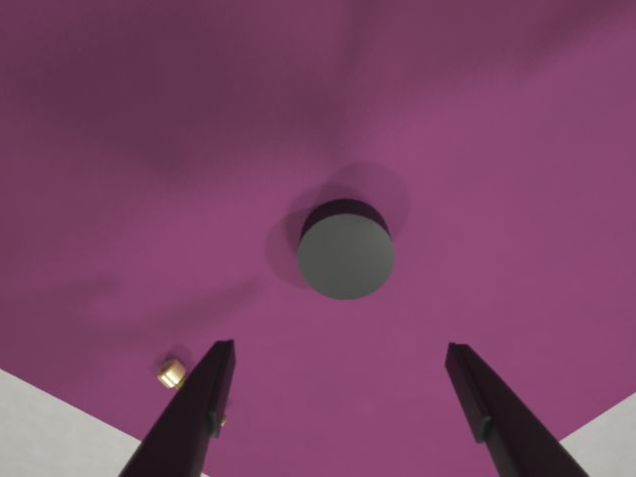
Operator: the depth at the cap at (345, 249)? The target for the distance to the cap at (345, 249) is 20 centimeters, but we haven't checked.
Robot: About 19 centimeters.
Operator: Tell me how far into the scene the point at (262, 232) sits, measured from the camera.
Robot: About 22 centimeters.
